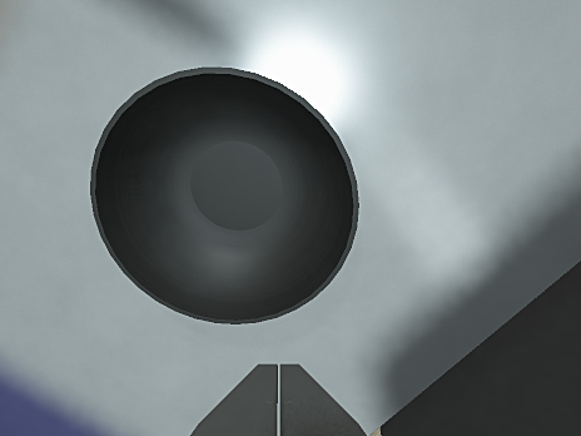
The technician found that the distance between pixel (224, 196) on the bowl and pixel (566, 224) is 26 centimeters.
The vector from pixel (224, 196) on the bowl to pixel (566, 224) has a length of 26 centimeters.
